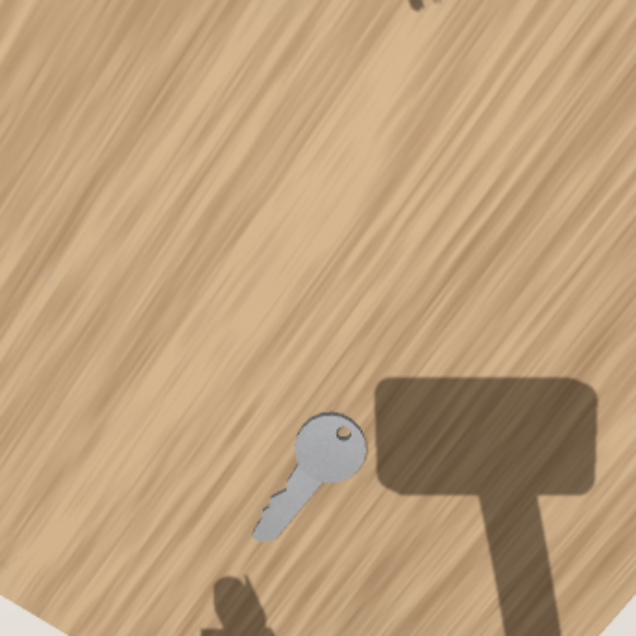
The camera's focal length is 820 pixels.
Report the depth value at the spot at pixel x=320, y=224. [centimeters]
20.7 cm
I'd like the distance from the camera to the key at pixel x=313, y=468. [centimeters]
21.4 cm
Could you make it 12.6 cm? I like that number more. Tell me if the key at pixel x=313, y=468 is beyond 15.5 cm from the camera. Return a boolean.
true
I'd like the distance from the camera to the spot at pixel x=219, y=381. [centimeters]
21.4 cm
